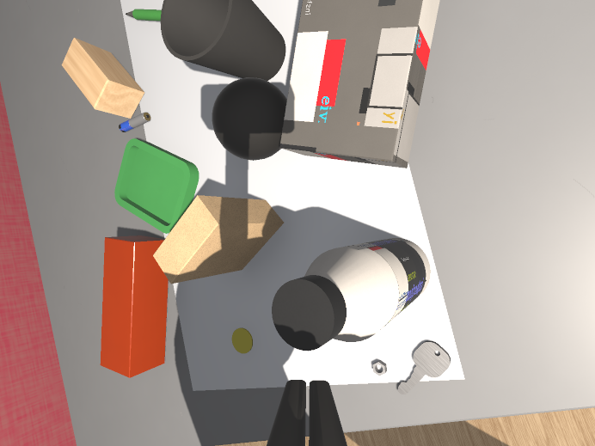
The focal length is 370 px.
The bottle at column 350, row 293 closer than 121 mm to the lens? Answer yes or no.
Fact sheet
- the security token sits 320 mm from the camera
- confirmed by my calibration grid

No

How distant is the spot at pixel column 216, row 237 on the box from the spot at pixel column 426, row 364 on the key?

Around 182 mm.

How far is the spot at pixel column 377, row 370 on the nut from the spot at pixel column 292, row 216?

Around 146 mm.

